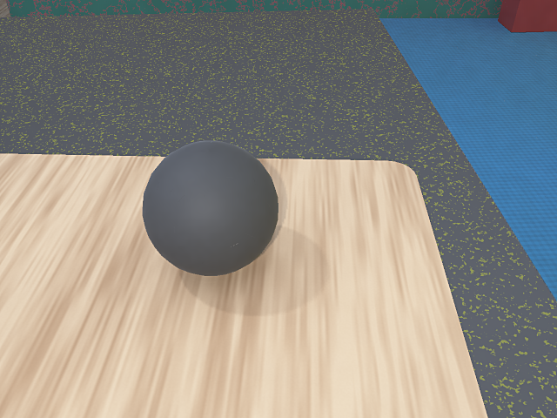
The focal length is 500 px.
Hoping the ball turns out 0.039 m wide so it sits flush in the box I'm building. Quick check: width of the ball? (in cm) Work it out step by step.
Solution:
Depth ~ 19.9 cm
Opposite edges: (143, 208), (278, 208)
Span in pixels = 278 - 143 = 135 px
Actual span = depth * span in pixels / focal length = 19.9 * 135 / 500 = 5.4 cm
